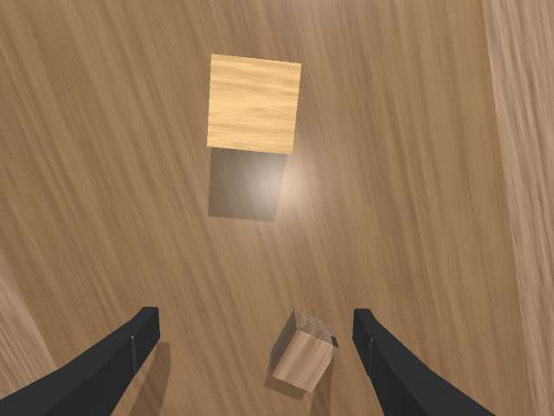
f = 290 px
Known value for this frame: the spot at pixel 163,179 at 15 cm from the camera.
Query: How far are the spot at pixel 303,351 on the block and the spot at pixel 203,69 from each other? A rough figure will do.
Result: approx. 15 cm
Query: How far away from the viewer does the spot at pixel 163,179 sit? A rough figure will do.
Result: 15 cm
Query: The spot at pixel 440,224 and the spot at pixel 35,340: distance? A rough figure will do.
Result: approx. 24 cm
